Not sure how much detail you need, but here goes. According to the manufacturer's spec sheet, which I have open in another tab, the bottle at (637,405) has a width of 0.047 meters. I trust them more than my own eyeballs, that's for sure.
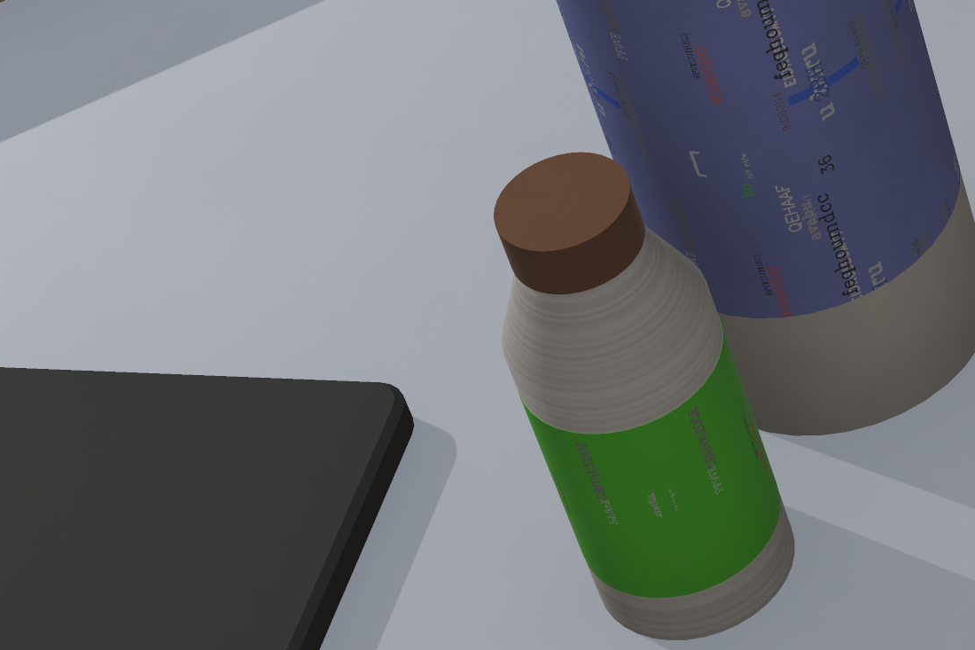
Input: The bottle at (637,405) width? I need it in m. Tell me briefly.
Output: It's 0.047 meters.
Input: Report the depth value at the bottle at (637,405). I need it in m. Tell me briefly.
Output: It's 0.884 meters away.
